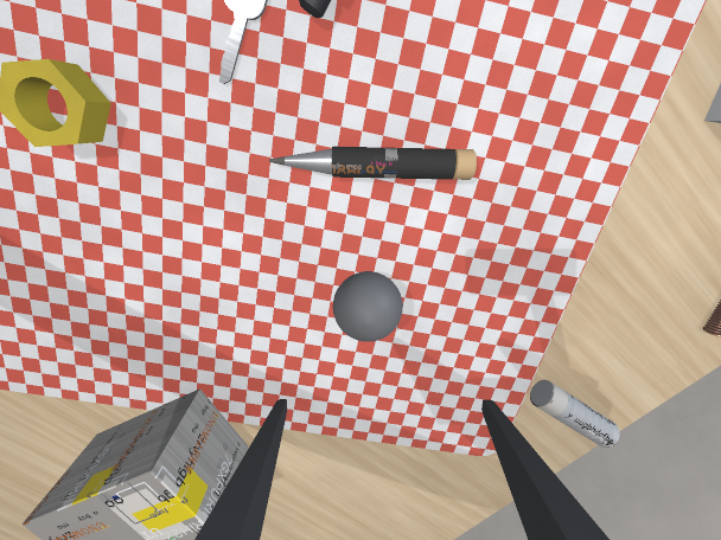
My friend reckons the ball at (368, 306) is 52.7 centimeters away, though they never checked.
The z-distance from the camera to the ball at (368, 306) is 20.5 centimeters.
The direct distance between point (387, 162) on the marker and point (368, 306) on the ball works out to 7.9 centimeters.
